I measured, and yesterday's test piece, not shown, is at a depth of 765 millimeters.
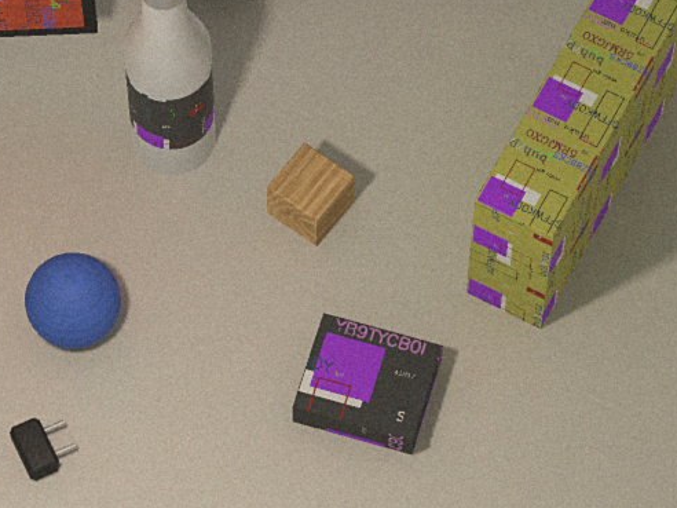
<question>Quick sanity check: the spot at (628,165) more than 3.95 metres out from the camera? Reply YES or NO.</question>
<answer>NO</answer>
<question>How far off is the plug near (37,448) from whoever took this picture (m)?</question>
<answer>2.49</answer>
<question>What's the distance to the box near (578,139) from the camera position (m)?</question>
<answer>2.45</answer>
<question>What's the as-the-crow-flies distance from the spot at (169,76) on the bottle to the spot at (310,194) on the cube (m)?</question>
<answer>0.14</answer>
